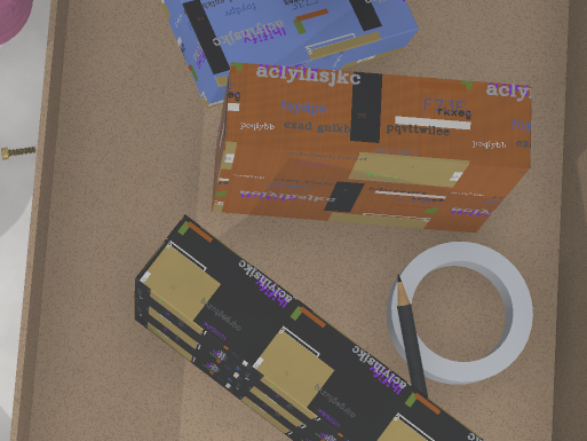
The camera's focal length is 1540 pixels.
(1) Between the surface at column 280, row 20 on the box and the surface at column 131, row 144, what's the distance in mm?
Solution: Roughly 151 millimetres.
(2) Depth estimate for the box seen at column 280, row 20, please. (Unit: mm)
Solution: Roughly 1147 millimetres.
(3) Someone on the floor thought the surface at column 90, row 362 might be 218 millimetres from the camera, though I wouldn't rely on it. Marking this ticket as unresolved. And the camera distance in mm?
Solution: Roughly 1153 millimetres.
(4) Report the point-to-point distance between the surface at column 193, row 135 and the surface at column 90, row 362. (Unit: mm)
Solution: Roughly 193 millimetres.
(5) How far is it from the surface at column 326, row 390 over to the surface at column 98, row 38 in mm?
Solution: Roughly 386 millimetres.
